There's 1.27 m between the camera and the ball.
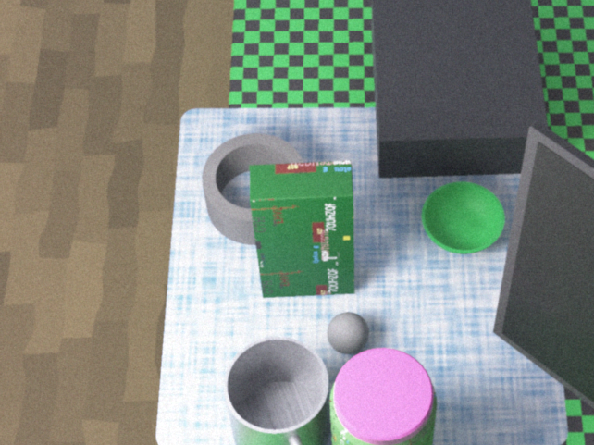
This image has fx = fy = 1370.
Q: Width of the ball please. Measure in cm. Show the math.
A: Distance from the camera = 127.0 cm (from the question)
Opposite edges: (327, 333), (368, 333)
Span in the image = 368 - 327 = 41 px
Actual span = distance from the camera × span in the image / focal length = 127.0 × 41 / 1370 = 3.8 cm
